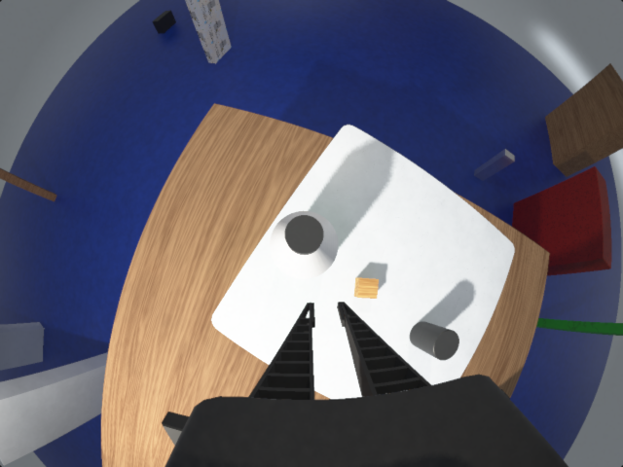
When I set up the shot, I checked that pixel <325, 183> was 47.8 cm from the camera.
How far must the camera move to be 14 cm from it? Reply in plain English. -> That comes to 33.8 cm.
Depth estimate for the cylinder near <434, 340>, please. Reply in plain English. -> The depth is 33.4 cm.
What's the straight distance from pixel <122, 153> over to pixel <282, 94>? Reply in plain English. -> 160.2 cm
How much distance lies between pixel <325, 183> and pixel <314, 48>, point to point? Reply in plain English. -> Straight line: 233.6 cm.
